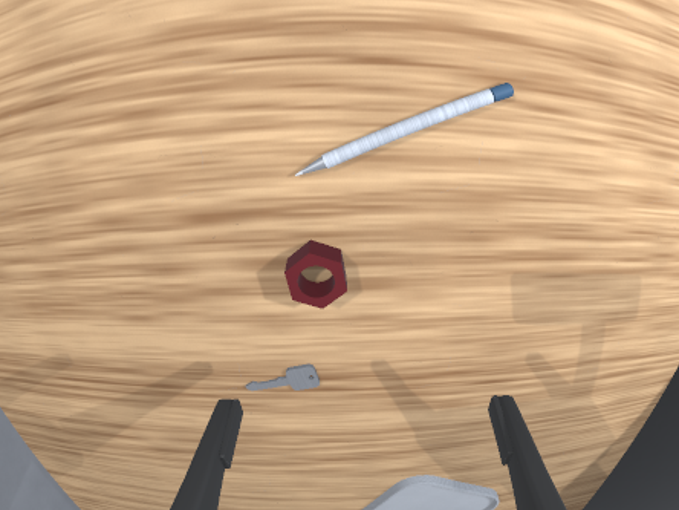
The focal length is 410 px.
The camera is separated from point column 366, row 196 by 0.22 m.
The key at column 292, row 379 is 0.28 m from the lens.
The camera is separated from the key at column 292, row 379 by 0.28 m.
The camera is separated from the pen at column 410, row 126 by 0.2 m.
